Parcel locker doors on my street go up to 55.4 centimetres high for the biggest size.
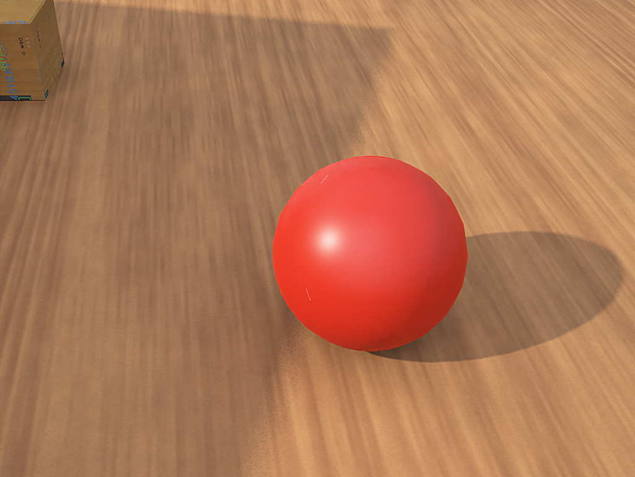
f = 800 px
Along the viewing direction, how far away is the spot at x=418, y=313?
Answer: around 21.4 centimetres
